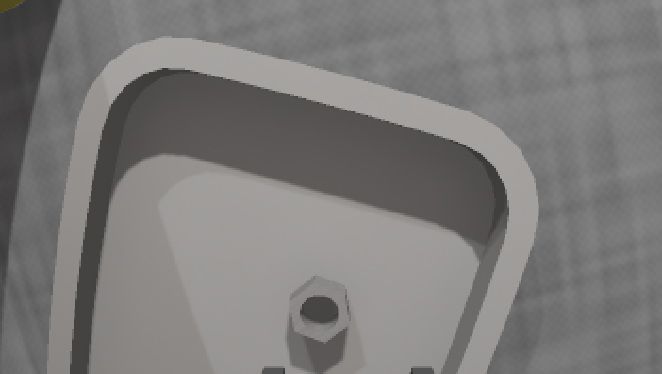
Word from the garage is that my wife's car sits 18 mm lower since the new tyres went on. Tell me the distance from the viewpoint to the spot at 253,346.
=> 129 mm
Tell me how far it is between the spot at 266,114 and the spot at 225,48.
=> 19 mm
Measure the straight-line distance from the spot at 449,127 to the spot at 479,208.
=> 24 mm
